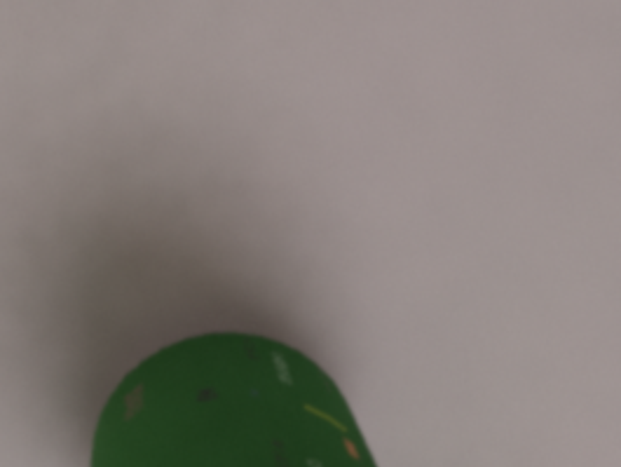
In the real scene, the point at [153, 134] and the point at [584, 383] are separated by 138 millimetres, point to point.
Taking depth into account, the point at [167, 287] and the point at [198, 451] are 82 millimetres apart.
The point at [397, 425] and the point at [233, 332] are 55 millimetres apart.
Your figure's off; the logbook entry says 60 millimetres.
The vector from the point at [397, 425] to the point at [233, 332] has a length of 60 millimetres.
